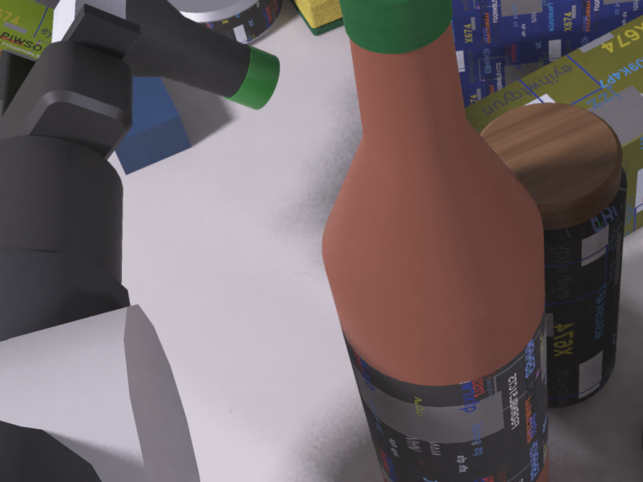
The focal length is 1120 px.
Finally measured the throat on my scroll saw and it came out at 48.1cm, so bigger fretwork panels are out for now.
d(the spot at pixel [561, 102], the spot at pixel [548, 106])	11.1cm
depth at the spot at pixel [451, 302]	35.5cm
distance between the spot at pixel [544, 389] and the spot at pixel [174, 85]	38.3cm
